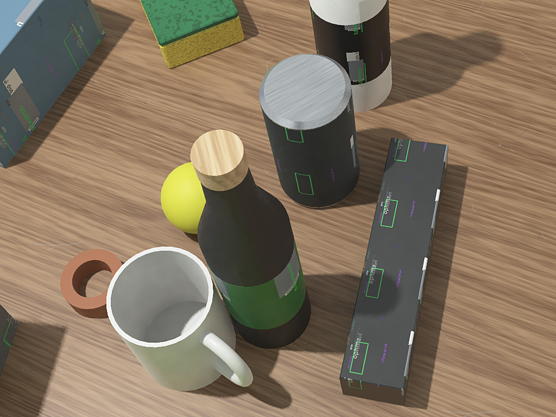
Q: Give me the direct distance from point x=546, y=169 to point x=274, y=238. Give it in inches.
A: 10.9
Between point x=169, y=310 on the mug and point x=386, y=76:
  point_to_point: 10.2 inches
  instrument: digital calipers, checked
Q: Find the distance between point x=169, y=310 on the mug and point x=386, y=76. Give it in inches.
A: 10.2
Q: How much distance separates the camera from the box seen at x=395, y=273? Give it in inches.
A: 27.4
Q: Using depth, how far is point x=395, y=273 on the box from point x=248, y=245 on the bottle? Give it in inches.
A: 6
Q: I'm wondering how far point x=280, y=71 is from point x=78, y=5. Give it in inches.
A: 9.4
